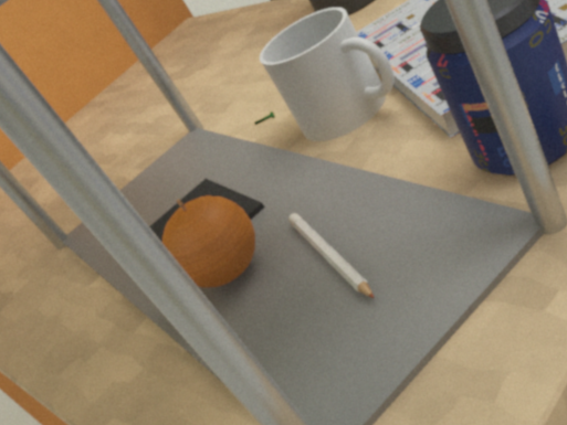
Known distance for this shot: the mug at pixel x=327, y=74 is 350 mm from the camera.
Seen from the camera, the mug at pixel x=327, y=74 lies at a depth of 350 mm.
